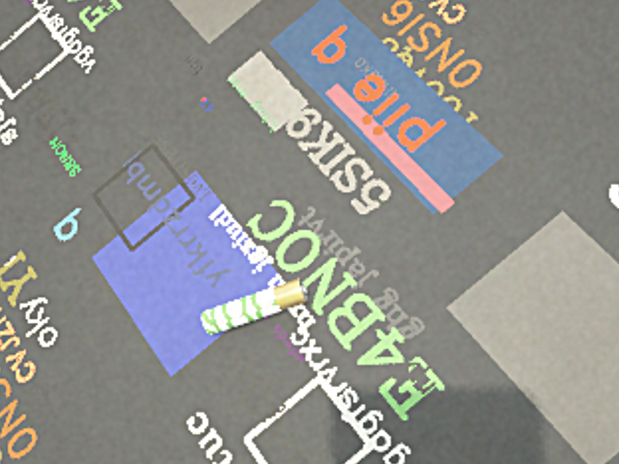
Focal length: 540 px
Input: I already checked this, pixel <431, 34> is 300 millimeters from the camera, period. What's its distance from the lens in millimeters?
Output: 300
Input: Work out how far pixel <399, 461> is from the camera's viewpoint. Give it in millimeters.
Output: 232
